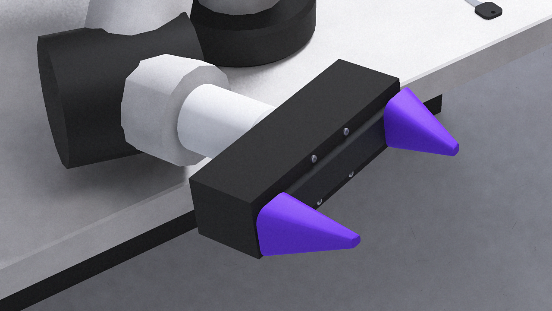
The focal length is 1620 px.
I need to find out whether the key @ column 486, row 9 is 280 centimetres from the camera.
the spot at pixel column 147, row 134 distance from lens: 109 centimetres
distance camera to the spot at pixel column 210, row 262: 227 centimetres
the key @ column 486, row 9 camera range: 134 centimetres
